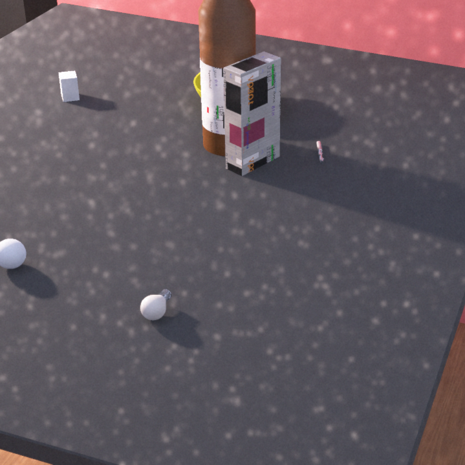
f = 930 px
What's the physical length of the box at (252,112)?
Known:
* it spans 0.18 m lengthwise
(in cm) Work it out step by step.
Physical size ≈ 18.0 cm (as stated)
No estimate is needed, so the answer is 18.0 cm.
